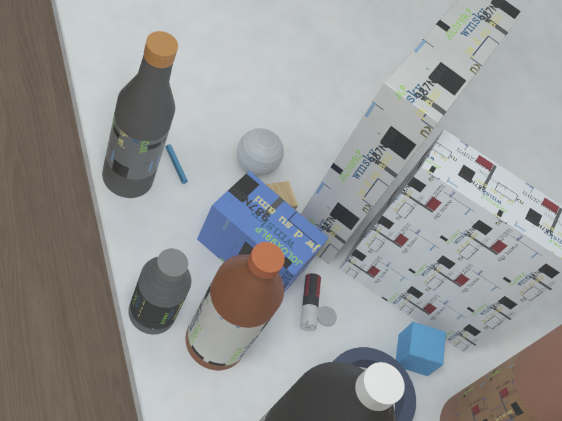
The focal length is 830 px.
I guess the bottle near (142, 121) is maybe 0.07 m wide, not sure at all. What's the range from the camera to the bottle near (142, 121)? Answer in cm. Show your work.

Actual span ≈ 5.8 cm
Edge pixels: (115, 106), (171, 122)
Span in the image = sqrt((171 - 115)^2 + (122 - 106)^2) = 58 px
Distance from the camera = focal length * actual span / span in the image = 830 * 5.8 / 58 = 83.0 cm
